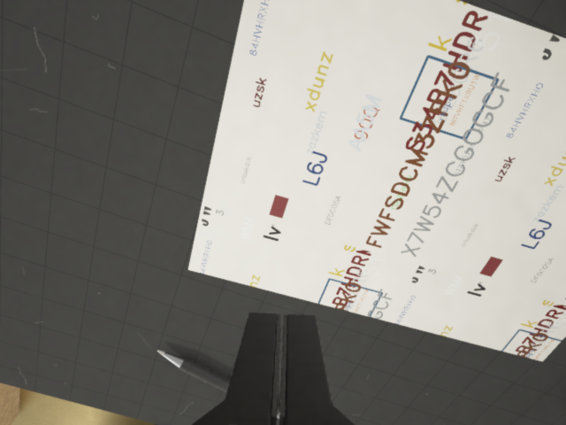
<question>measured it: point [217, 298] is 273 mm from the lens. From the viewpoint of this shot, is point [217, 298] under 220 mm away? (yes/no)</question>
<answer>No.</answer>
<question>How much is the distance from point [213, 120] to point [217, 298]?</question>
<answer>I get 138 mm.</answer>
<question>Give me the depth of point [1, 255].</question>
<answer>263 mm.</answer>
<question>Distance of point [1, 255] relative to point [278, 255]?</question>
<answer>I get 208 mm.</answer>
